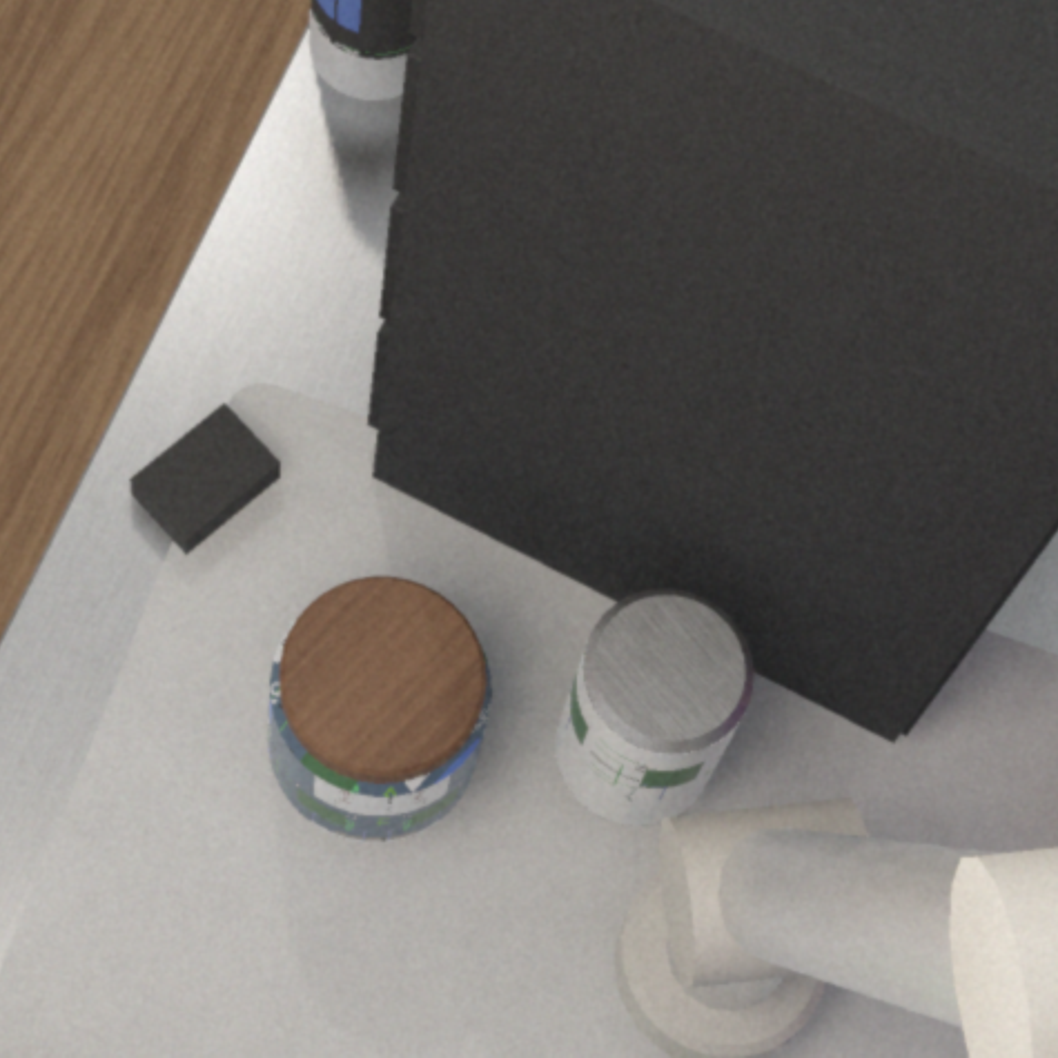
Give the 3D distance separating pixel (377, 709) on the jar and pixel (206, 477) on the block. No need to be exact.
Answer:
6 inches.
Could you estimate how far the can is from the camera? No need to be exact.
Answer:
46 inches.
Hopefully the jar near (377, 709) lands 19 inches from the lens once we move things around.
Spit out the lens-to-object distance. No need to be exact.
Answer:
47 inches.
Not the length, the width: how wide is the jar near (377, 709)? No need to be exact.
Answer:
3 inches.
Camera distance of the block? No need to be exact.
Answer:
52 inches.
